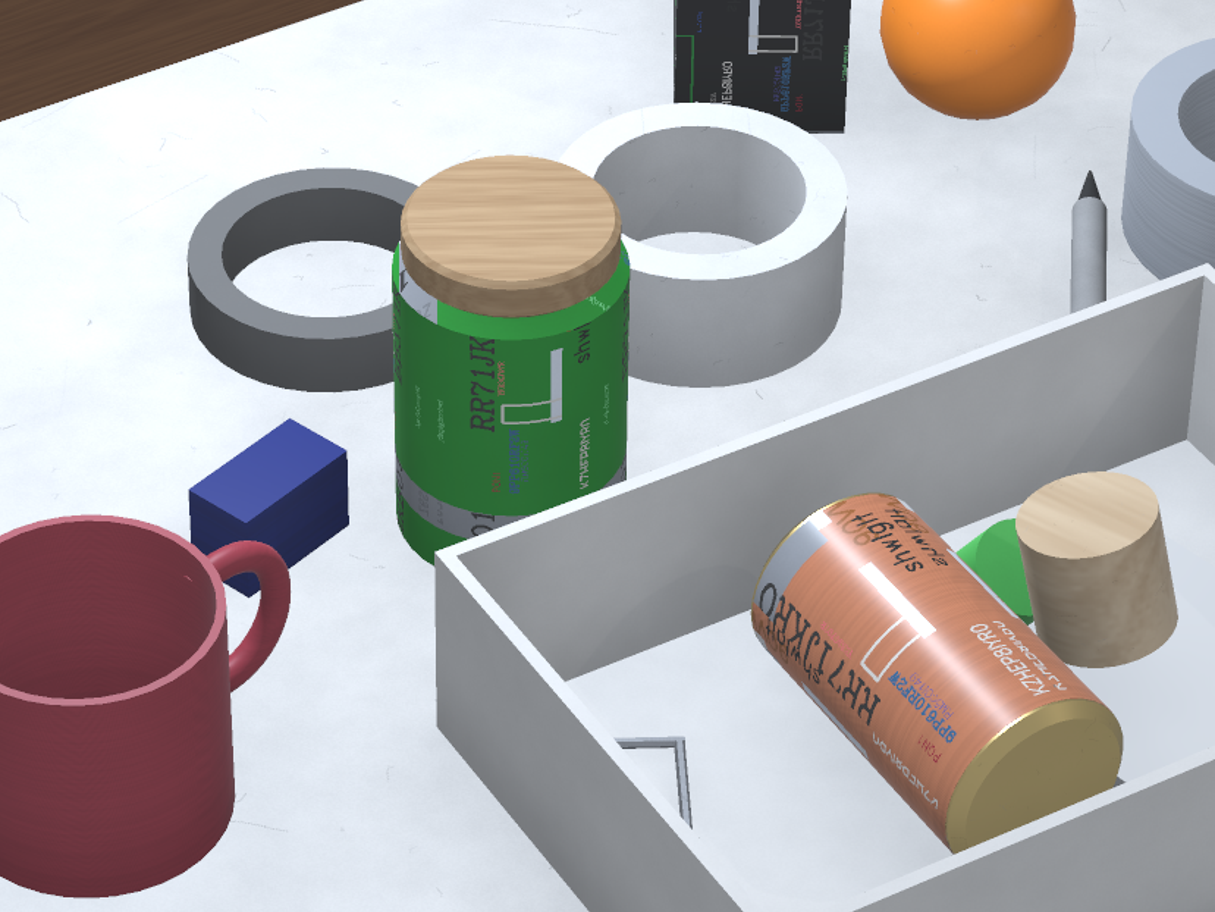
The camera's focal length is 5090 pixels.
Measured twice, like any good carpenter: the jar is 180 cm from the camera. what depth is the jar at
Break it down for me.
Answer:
Depth = 180.0 cm (given)
No estimate is needed, so the answer is 180.0 cm.
